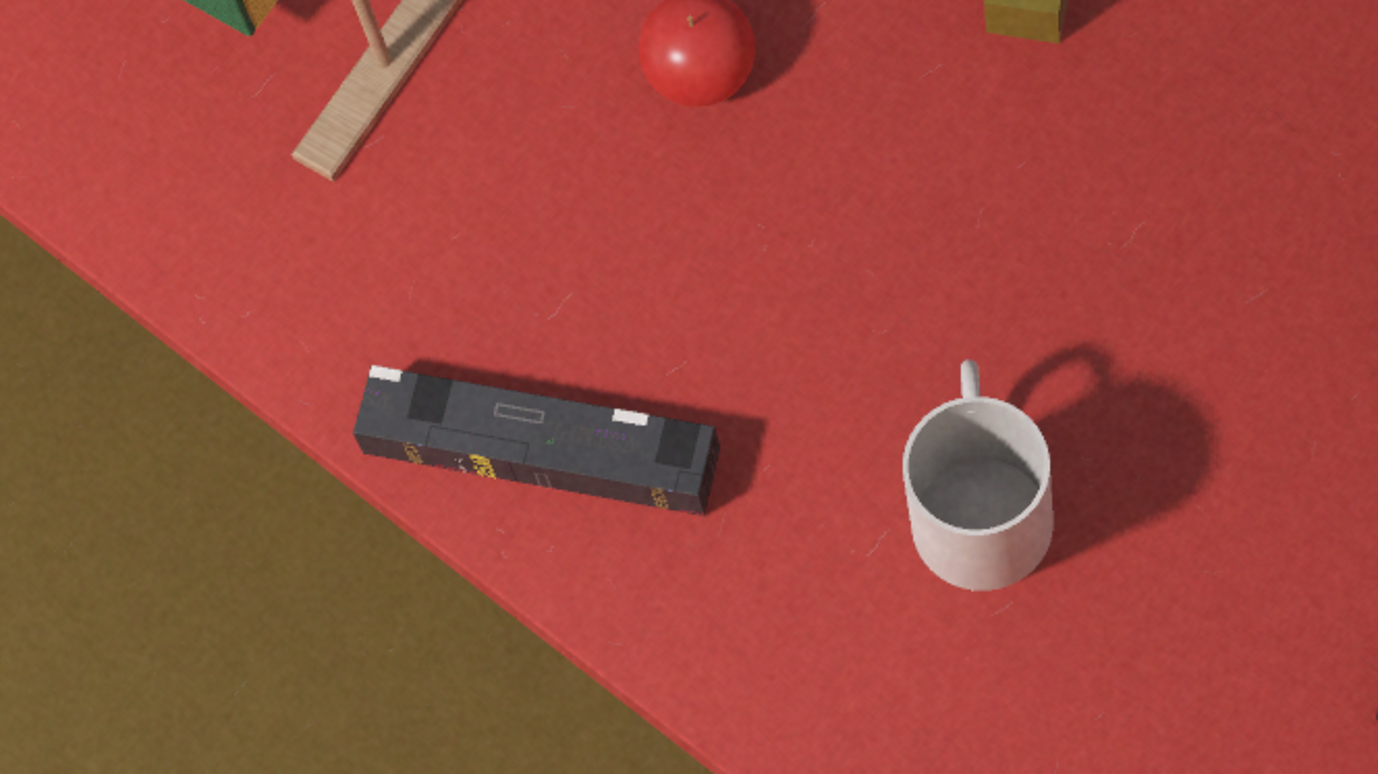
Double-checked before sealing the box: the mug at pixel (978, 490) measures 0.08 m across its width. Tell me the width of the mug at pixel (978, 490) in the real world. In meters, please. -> 0.08 m
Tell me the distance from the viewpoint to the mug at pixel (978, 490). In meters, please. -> 2.29 m
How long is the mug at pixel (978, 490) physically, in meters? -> 0.13 m
